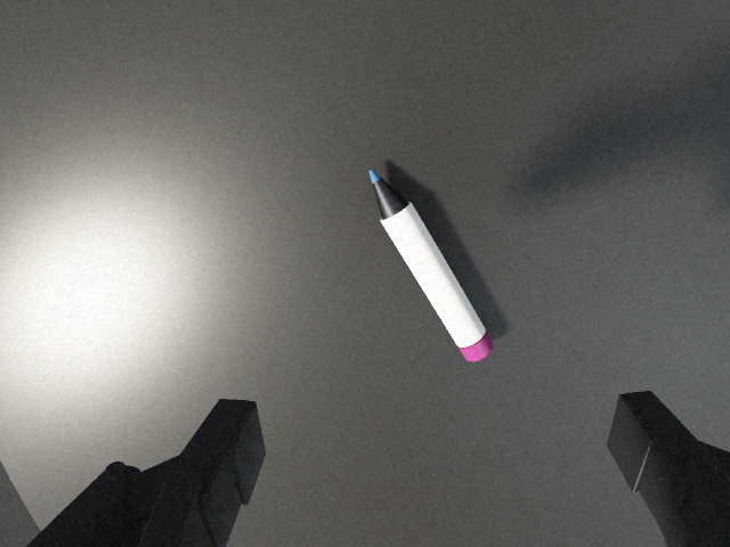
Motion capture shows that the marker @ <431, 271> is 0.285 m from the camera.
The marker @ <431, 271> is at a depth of 0.285 m.
